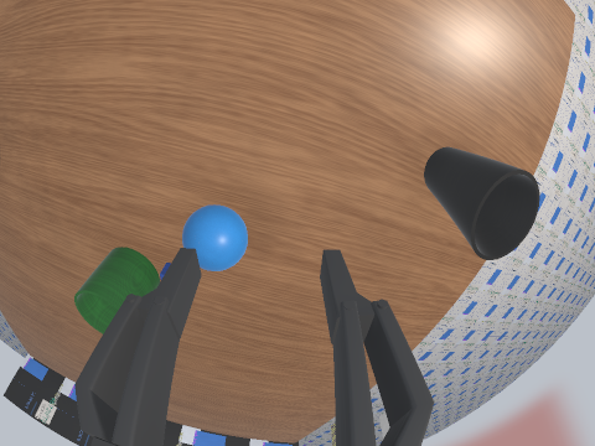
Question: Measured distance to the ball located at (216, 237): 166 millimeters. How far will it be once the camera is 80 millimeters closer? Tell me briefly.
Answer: It works out to 86 millimeters.

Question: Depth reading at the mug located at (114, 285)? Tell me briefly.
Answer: It's 181 millimeters away.

